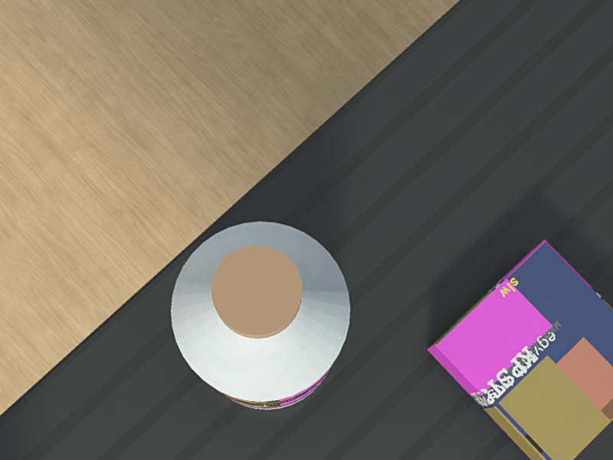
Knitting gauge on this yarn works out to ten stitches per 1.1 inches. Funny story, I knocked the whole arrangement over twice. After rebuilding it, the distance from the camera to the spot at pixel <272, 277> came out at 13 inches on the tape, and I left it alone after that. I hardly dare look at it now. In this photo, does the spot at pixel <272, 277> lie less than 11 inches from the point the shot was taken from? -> No.
